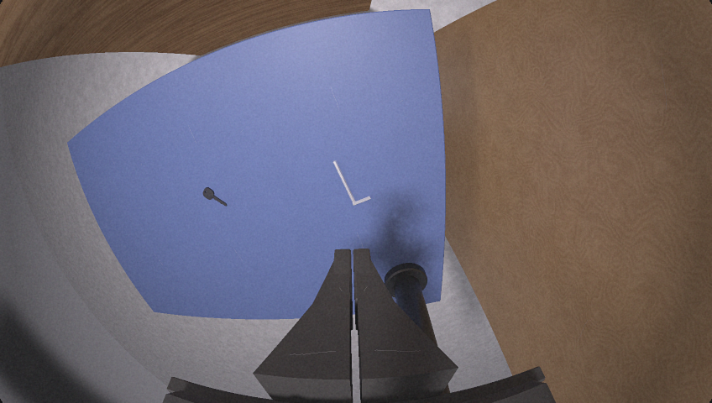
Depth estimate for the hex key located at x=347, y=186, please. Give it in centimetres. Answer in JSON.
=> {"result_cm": 41}
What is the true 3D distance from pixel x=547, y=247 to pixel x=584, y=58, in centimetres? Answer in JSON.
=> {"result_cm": 24}
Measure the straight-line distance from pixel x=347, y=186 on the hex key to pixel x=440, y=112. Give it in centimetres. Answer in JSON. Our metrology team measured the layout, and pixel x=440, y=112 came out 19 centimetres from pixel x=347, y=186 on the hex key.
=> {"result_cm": 19}
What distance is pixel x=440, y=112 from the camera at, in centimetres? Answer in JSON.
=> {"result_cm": 36}
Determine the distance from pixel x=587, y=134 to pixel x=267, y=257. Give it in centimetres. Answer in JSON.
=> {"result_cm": 54}
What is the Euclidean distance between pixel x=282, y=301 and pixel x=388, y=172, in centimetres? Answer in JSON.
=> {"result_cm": 38}
